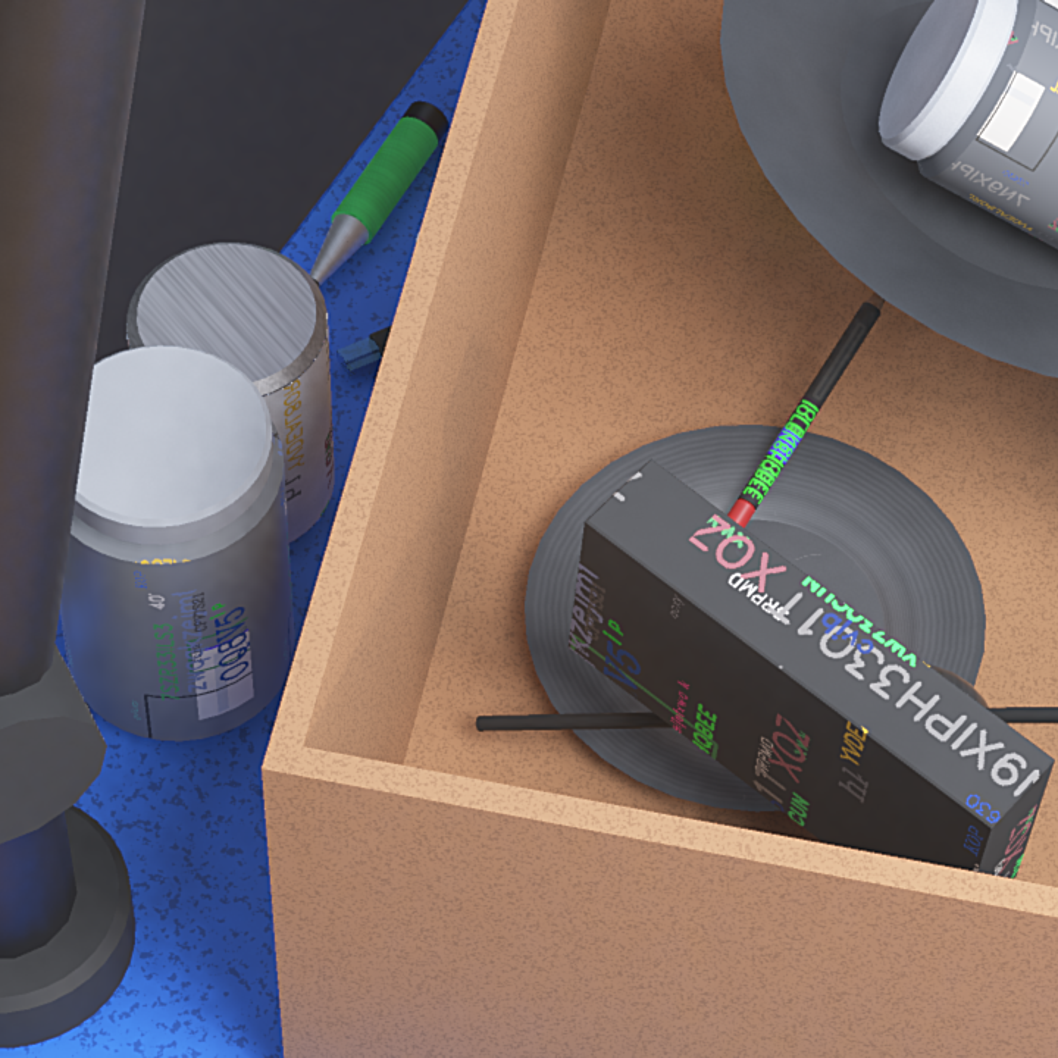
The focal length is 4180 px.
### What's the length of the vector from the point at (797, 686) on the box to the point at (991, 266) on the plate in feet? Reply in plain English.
The vector from the point at (797, 686) on the box to the point at (991, 266) on the plate has a length of 0.6 ft.

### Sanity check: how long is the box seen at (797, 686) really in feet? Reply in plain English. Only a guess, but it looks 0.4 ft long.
Along its longest axis, the box seen at (797, 686) measures 0.6 ft.

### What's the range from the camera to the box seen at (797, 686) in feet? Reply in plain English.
Relative to the camera, the box seen at (797, 686) sits at a depth of 4.7 ft.

